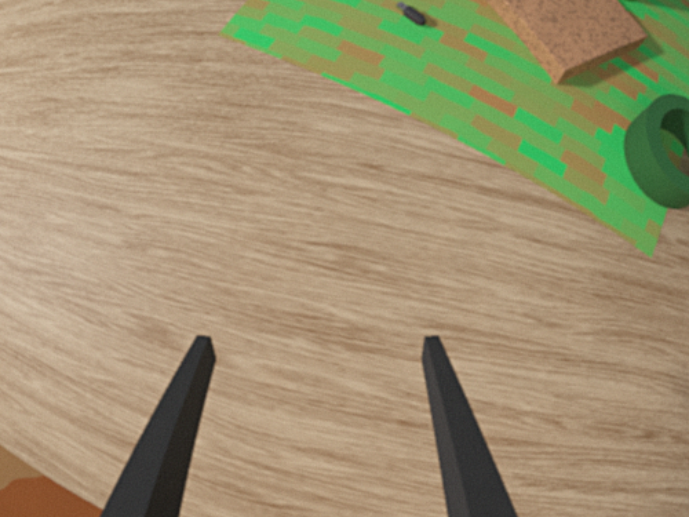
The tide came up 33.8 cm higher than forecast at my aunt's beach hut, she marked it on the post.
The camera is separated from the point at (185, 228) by 40.2 cm.
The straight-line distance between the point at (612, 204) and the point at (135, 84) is 53.8 cm.
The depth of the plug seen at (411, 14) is 40.1 cm.
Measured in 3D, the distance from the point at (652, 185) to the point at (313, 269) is 33.8 cm.
